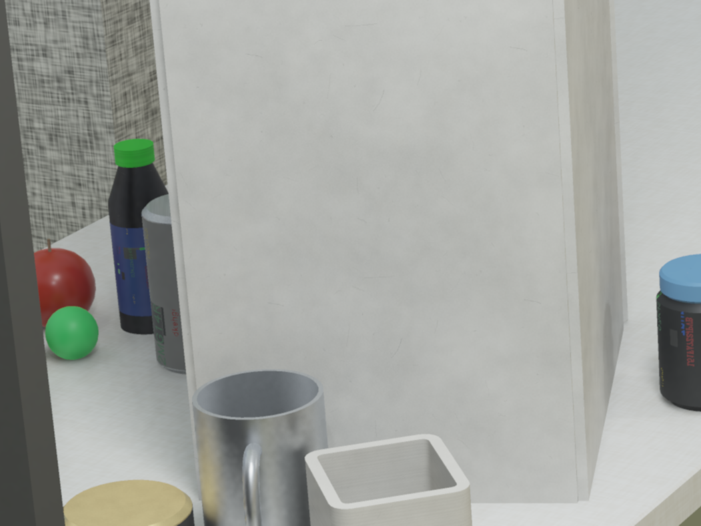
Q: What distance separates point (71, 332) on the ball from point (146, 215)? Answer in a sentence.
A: The distance is about 0.4ft.
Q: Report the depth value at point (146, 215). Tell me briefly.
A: Maybe 7ft.
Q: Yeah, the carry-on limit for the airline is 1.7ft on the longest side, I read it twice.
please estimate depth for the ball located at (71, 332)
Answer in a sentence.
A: It's about 7.2ft away.
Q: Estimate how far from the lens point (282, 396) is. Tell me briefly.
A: 6.1ft, roughly.
